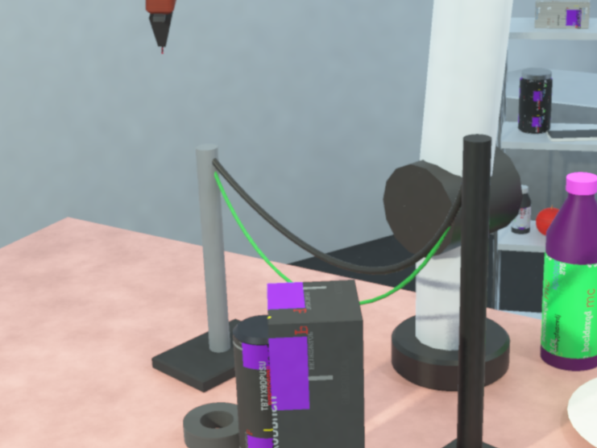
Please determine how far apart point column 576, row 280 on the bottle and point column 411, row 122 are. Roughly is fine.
Around 259cm, point to point.
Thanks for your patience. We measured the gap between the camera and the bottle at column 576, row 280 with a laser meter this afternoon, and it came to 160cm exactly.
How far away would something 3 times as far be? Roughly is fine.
Going by the figure you gave, it's 480cm.
